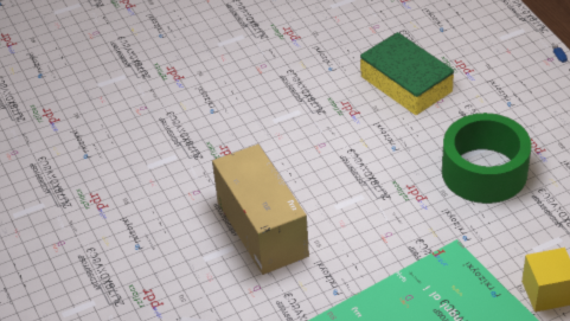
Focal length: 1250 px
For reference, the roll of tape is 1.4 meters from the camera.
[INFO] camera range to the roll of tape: 1.4 meters.
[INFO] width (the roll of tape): 0.09 meters.
